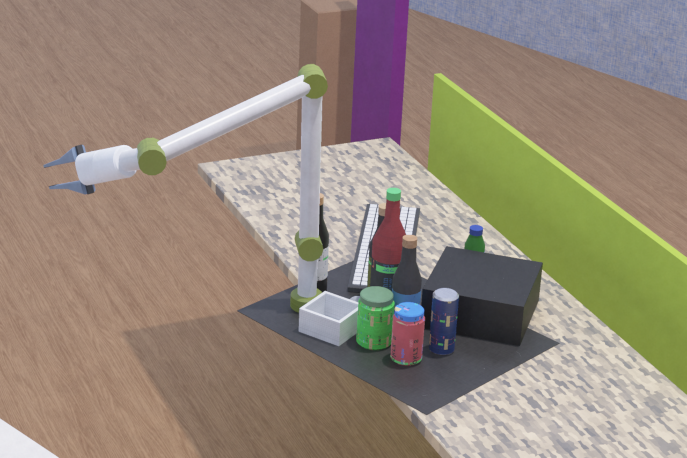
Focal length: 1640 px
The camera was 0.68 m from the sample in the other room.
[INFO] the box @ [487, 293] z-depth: 3.41 m
